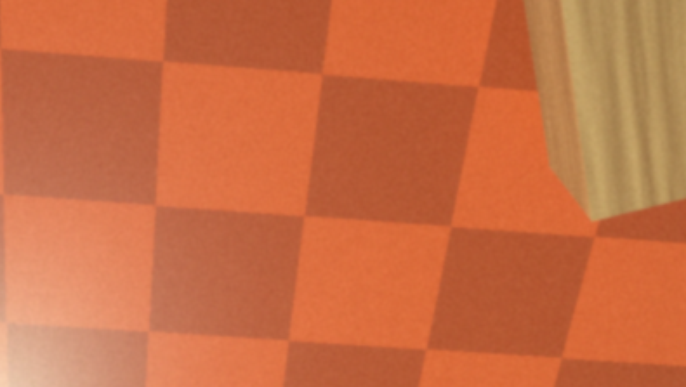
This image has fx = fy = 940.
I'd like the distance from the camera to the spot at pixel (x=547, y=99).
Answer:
212 mm
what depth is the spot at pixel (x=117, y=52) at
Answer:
205 mm
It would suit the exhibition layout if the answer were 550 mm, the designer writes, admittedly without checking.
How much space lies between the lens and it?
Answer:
205 mm
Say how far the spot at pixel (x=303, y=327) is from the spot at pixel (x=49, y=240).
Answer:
68 mm
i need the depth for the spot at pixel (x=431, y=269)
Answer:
238 mm
